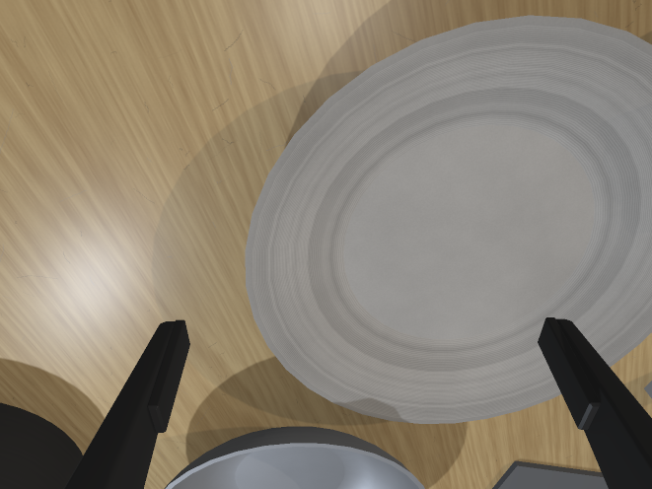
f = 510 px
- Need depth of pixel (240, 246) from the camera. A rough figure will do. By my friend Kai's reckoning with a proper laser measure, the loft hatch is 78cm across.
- 24cm
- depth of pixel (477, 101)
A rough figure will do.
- 20cm
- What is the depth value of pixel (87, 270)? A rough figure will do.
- 24cm
